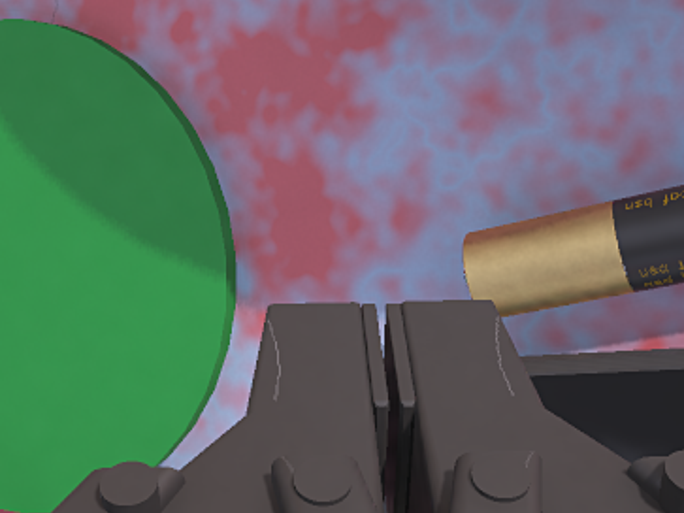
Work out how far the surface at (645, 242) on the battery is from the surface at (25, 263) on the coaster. About 11.7 cm
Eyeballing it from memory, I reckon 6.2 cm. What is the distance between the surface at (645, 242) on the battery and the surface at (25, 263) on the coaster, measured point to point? About 11.7 cm
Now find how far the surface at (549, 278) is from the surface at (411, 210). About 3 cm
